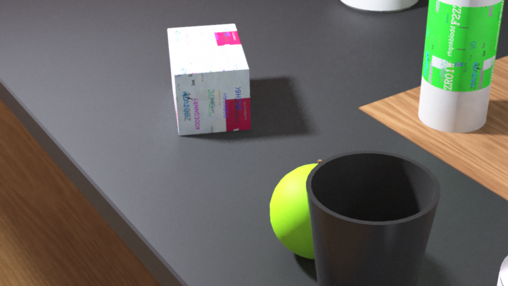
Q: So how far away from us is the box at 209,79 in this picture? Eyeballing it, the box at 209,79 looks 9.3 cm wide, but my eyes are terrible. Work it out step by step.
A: Actual span: about 6.5 cm
Endpoints: (172, 82), (249, 75)
Span in pixels = sqrt((249 - 172)^2 + (82 - 75)^2) = 77 px
Focal length: about 830 px
Distance from the camera = focal length * actual span / span in pixels = 830 * 6.5 / 77 = 70.1 cm
